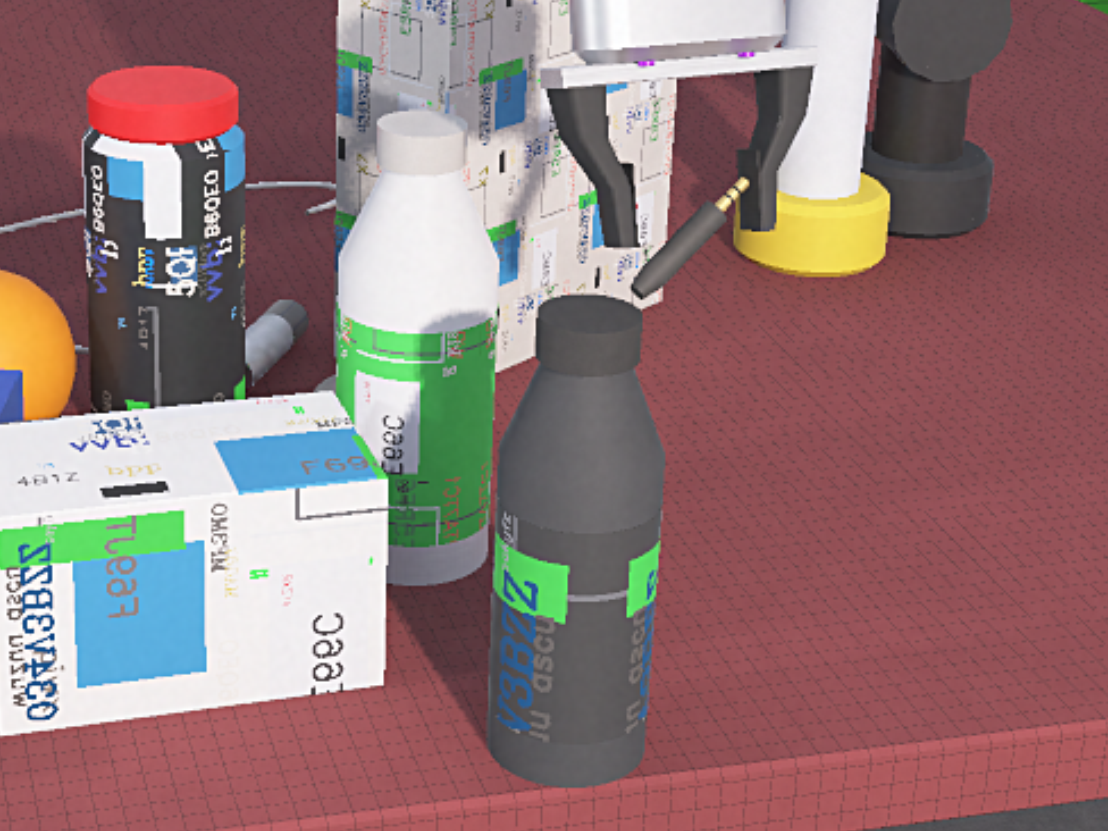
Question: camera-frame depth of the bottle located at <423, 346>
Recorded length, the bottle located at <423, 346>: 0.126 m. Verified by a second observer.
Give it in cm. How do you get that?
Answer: Physical size ≈ 12.6 cm (as stated)
Edges: (407, 584), (424, 113)
Size in the image = sqrt((424 - 407)^2 + (584 - 113)^2) = 471 px
Focal length ≈ 2300 px
Distance = focal length * physical size / size in the image = 2300 * 12.6 / 471 = 61.5 cm
